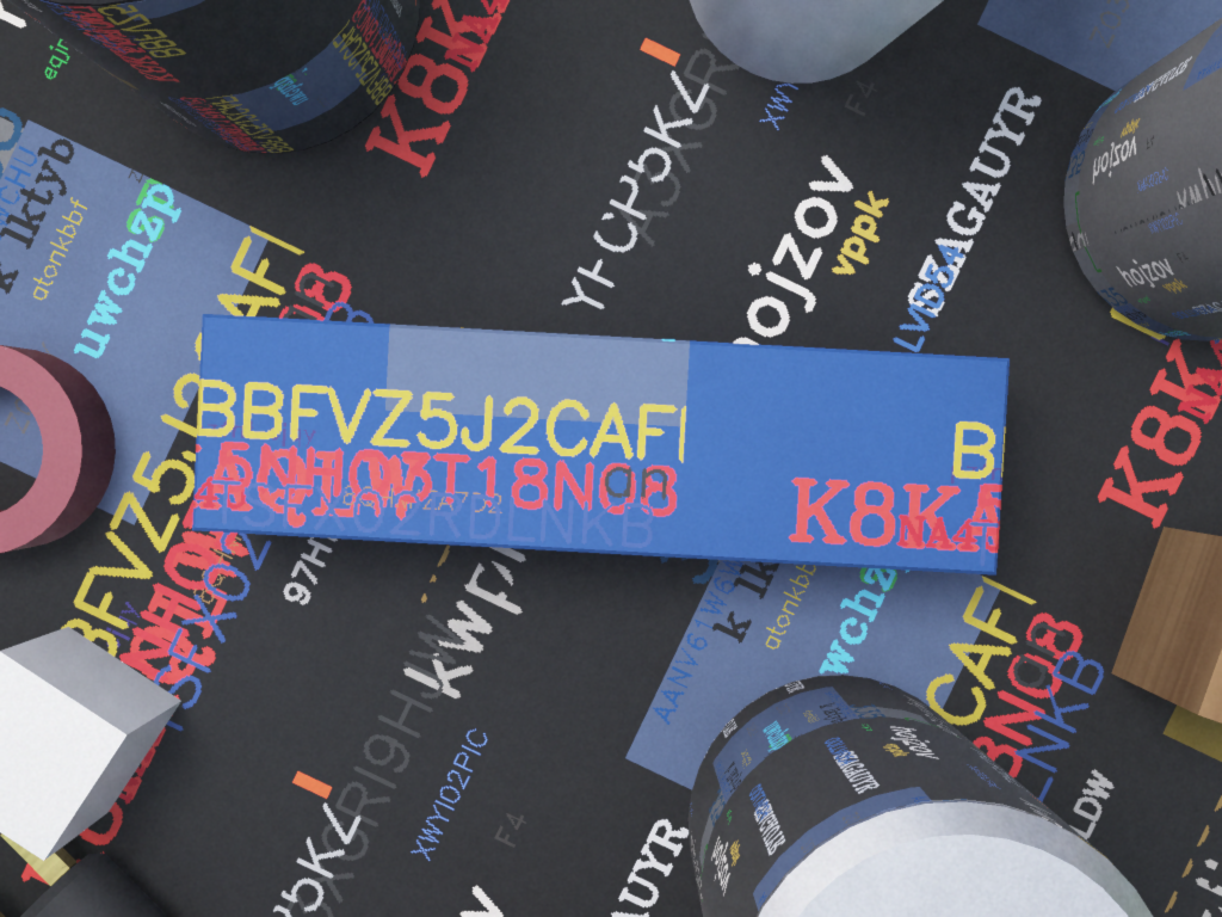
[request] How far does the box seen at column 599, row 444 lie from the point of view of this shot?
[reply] About 25.9 centimetres
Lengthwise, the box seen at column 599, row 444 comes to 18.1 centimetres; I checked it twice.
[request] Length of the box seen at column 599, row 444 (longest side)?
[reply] 18.1 centimetres
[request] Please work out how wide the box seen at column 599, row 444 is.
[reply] About 4.8 centimetres
